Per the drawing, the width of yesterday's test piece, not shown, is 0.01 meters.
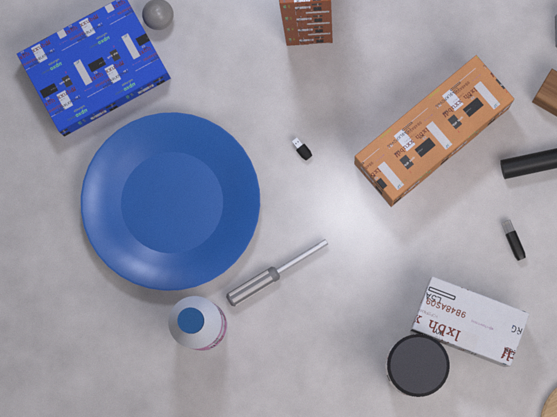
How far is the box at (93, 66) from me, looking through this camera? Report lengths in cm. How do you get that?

Physical size ≈ 15.3 cm
Edge pixels: (39, 95), (147, 36)
Apparent size = √((147 - 39)² + (95 - 36)²) = 123 px
Focal length ≈ 1560 px
Depth = focal length · physical size / apparent size = 1560 · 15.3 / 123 = 194.0 cm
